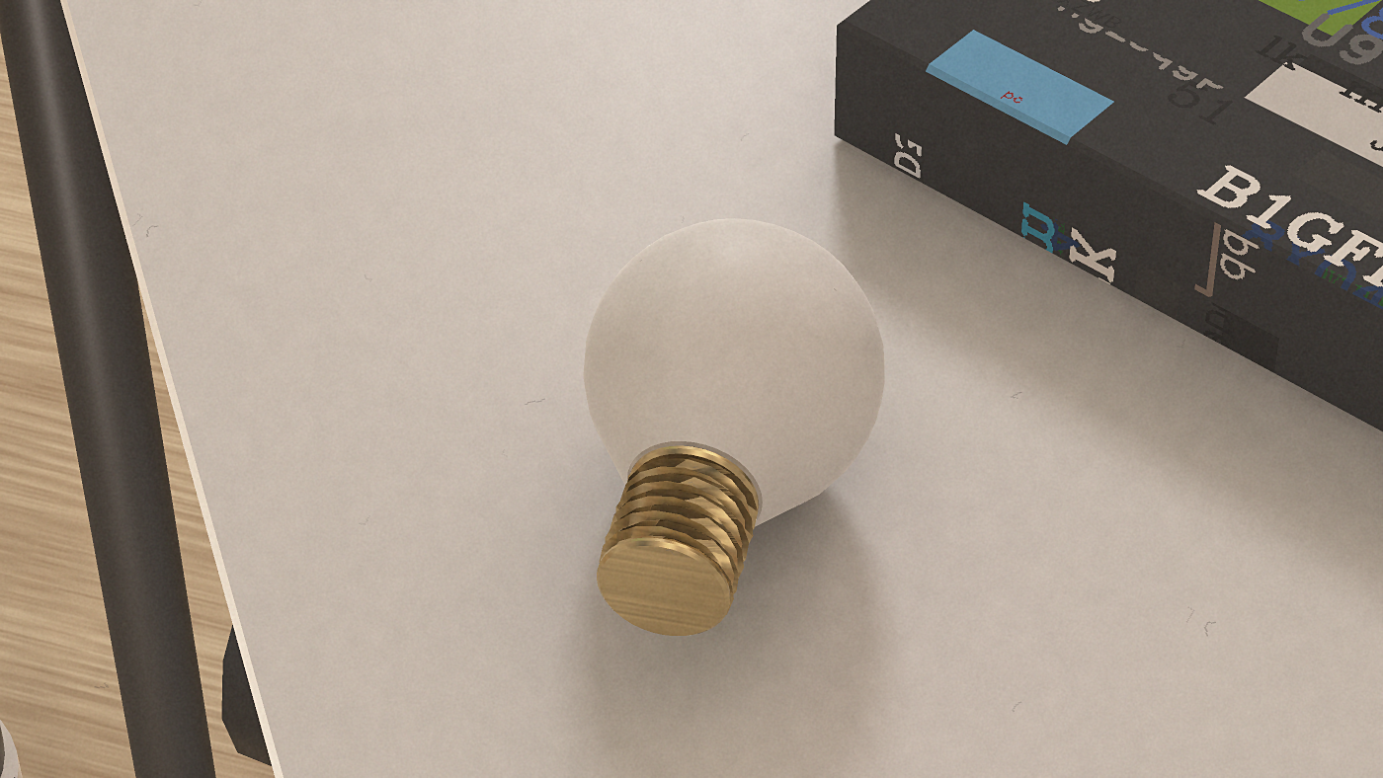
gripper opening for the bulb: 0.035 meters.
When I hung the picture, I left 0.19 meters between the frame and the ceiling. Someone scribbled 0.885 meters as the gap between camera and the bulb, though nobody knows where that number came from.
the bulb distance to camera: 0.434 meters.
